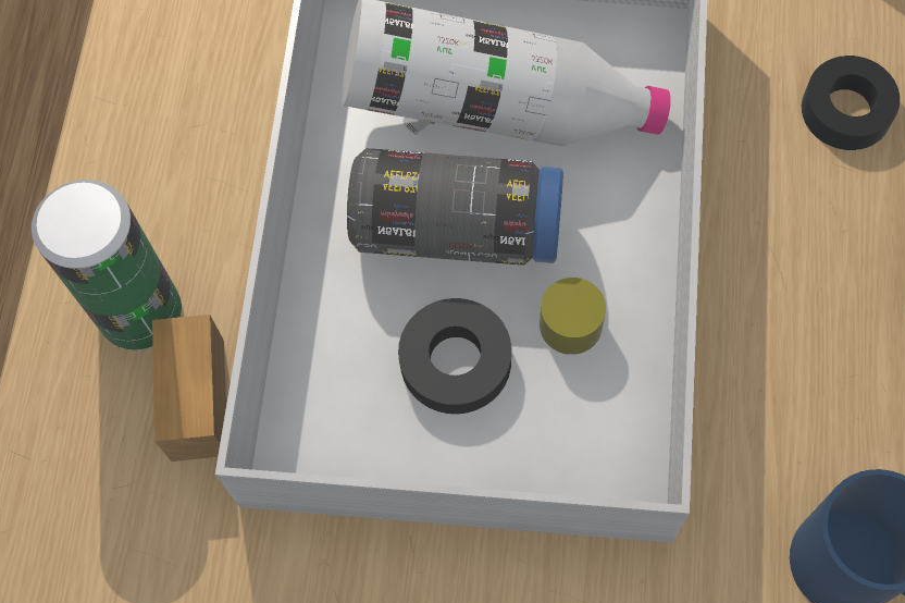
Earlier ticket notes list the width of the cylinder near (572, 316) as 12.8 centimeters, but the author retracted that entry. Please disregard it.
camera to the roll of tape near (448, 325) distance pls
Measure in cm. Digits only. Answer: 82.1
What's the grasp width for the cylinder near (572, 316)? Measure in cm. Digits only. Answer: 3.8
